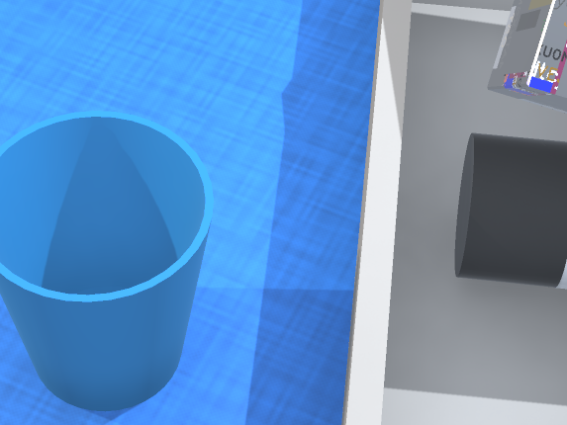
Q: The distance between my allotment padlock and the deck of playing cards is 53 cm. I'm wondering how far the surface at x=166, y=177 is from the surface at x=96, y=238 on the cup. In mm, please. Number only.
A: 53
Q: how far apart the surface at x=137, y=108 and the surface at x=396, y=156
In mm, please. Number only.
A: 160
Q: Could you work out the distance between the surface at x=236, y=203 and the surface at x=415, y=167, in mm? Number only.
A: 82
